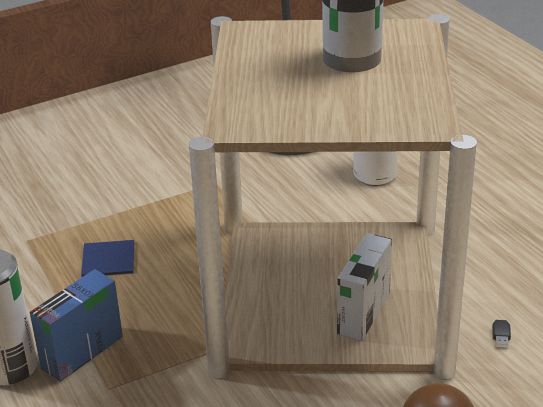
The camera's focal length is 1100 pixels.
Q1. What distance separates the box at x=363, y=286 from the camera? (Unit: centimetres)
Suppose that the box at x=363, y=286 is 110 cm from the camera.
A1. 110 cm

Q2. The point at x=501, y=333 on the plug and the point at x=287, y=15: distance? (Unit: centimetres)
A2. around 50.7 cm

